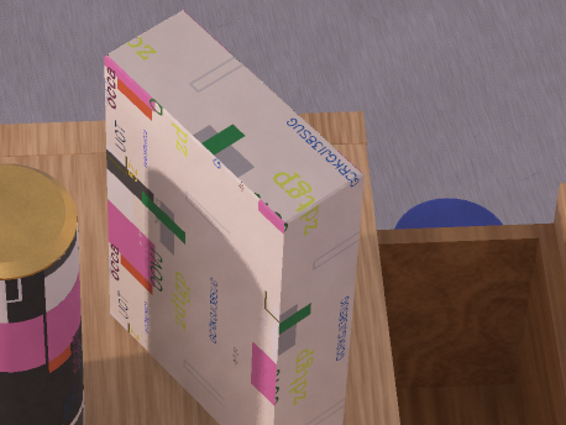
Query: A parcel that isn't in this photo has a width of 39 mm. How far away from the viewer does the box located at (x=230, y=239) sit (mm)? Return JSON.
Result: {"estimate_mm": 1039}
